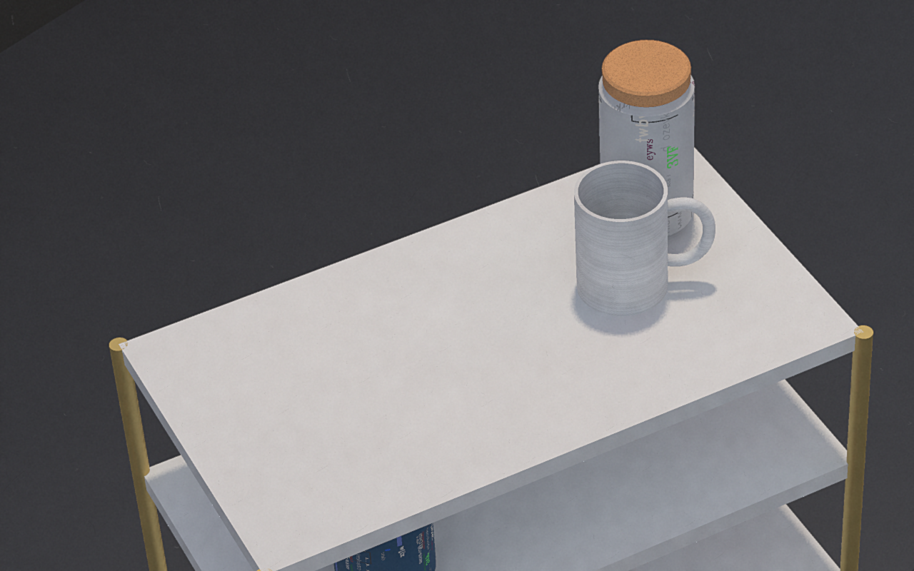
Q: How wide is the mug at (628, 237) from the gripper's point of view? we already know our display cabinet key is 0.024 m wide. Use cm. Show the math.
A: Depth ~ 224.1 cm
Endpoints: (576, 239), (714, 235)
Apparent span = sqrt((714 - 576)**2 + (239 - 235)**2) = 138 px
Focal length ~ 2940 px
Physical span = depth * apparent span / focal length = 224.1 * 138 / 2940 = 10.5 cm
